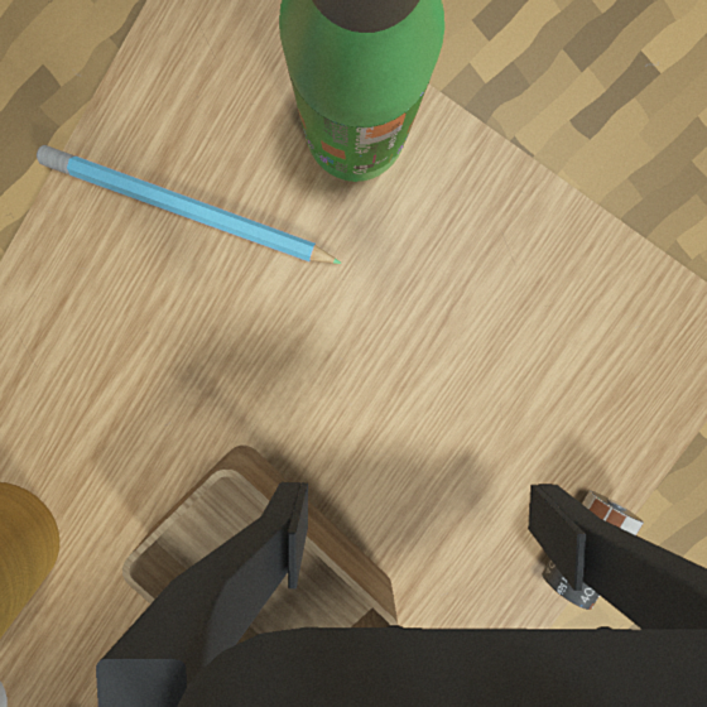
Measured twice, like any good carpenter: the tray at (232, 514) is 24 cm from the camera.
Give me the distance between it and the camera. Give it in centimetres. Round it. 24
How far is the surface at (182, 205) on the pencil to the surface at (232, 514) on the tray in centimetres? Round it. 15
